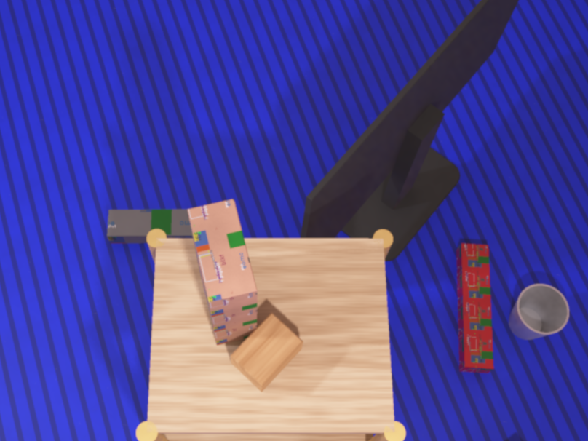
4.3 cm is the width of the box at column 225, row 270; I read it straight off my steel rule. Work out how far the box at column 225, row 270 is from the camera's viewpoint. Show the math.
Actual size = 4.3 cm (given)
Endpoints: (201, 277), (250, 266)
Apparent size = sqrt((250 - 201)**2 + (277 - 266)**2) = 50 px
Focal length ~ 860 px
Depth = focal length * actual size / apparent size = 860 * 4.3 / 50 = 74.0 cm
